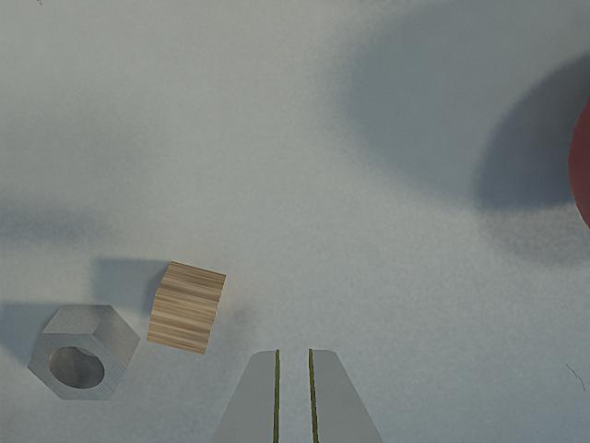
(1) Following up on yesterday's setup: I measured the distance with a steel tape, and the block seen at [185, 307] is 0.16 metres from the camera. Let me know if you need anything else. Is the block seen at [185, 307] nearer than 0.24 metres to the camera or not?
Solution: yes
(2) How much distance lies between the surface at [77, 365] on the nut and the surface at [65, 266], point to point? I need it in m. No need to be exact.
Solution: approximately 0.04 metres
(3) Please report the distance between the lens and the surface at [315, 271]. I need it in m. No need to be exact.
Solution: approximately 0.18 metres
